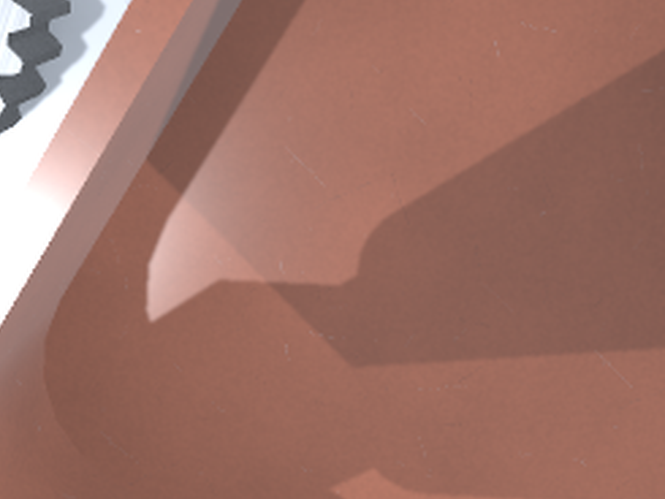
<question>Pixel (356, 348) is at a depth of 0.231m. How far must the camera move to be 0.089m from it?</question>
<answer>0.142m</answer>
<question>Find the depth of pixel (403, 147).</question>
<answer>0.219m</answer>
